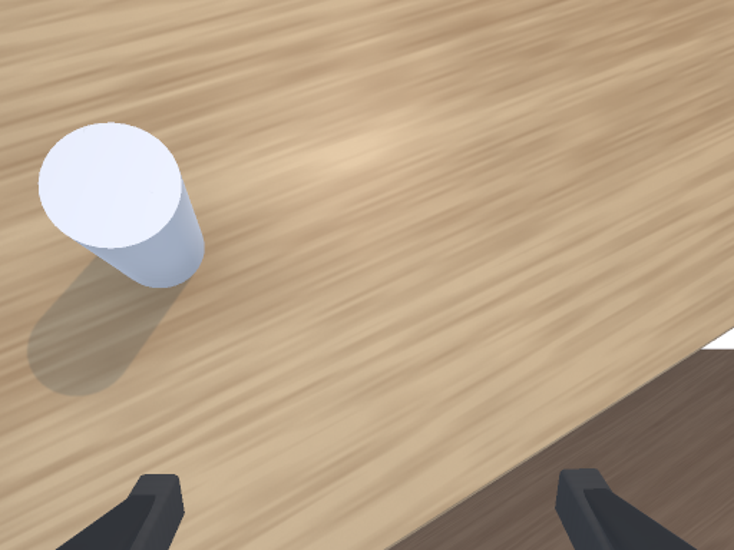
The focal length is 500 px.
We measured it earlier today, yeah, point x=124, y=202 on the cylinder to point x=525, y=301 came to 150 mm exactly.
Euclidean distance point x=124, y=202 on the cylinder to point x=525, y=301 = 150 mm
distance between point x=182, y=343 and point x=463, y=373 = 102 mm
